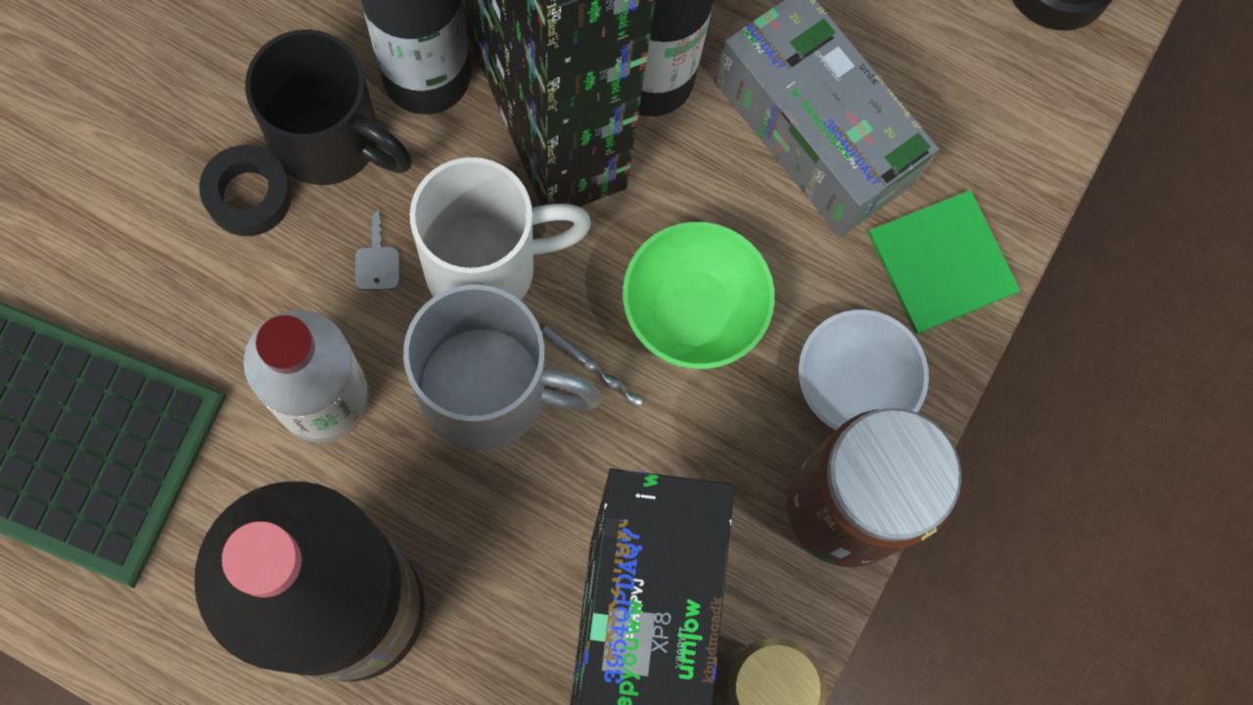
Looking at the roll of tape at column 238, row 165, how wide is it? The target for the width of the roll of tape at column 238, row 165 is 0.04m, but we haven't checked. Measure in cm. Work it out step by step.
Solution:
Depth ≈ 96.0 cm
Endpoints: (209, 214), (282, 166)
Apparent size = sqrt((282 - 209)^2 + (214 - 166)^2) = 87 px
Focal length ≈ 1500 px
Actual size = depth * apparent size / focal length = 96.0 * 87 / 1500 = 5.6 cm
